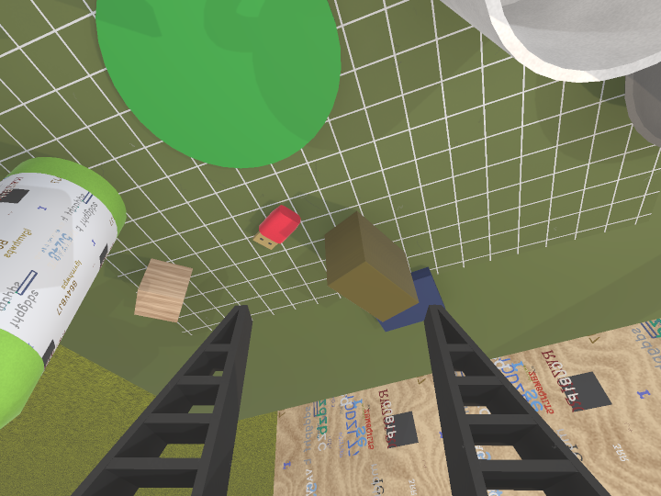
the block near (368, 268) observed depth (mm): 197
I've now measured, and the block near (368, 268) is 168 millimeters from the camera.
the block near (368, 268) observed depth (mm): 168
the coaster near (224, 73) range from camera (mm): 138
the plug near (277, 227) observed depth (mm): 186
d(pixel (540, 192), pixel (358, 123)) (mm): 104
